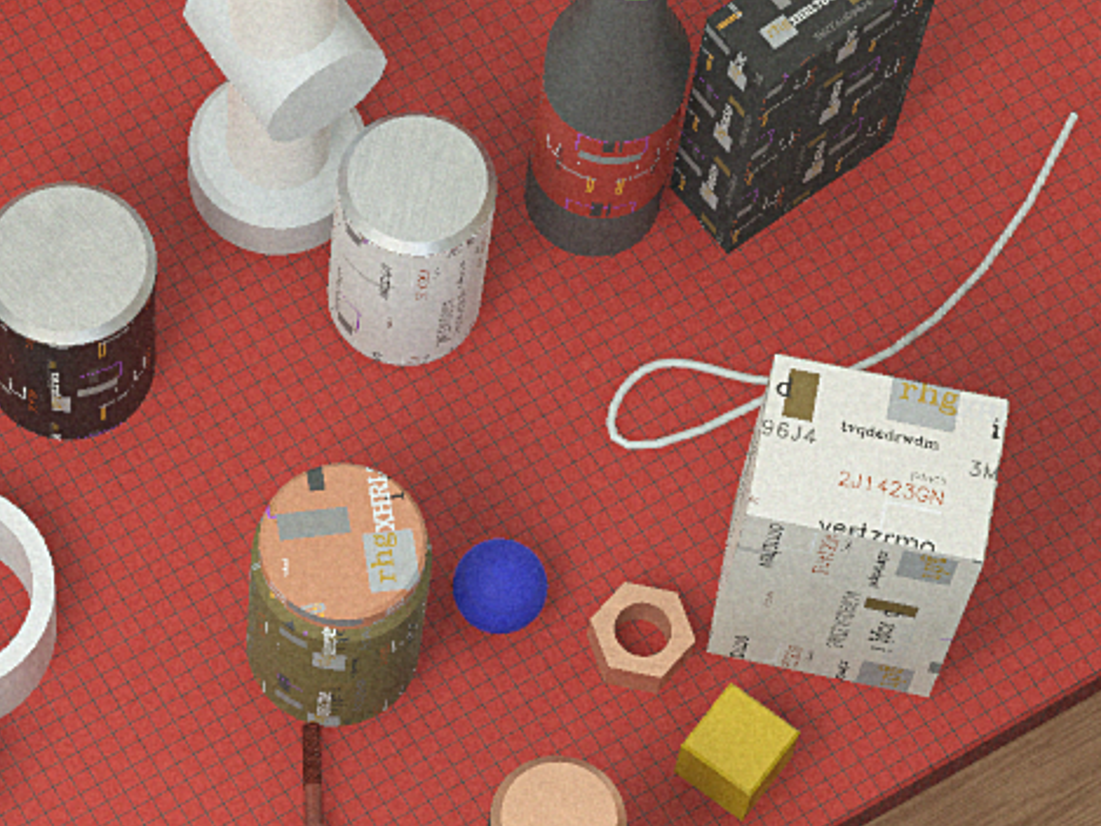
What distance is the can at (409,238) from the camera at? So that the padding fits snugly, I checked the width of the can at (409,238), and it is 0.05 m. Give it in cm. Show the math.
True span ≈ 5.0 cm (your figure)
Edges: (335, 229), (487, 248)
Span in the image = √((487 − 335)² + (248 − 229)²) = 153 px
Focal length ≈ 5150 px
Depth = focal length × true span ÷ span in the image = 5150 × 5.0 ÷ 153 = 168.3 cm
